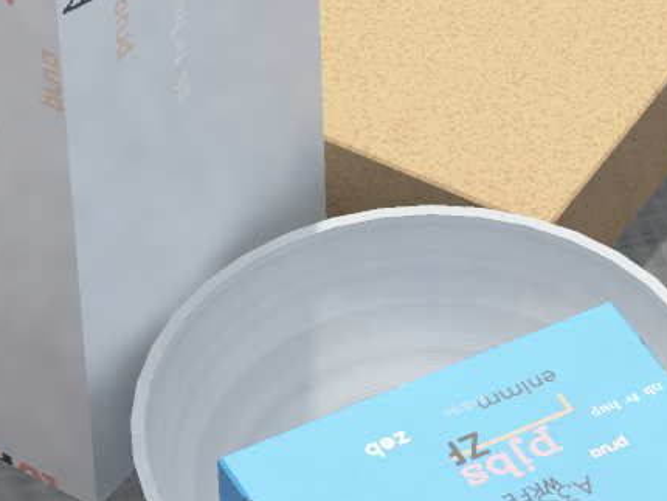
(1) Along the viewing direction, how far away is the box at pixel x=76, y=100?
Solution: about 113 cm
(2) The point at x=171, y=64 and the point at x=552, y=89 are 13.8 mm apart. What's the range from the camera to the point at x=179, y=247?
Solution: about 120.1 cm
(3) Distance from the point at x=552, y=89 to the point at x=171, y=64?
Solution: Roughly 13.8 cm. The 13.8 mm figure must have the wrong number or unit.
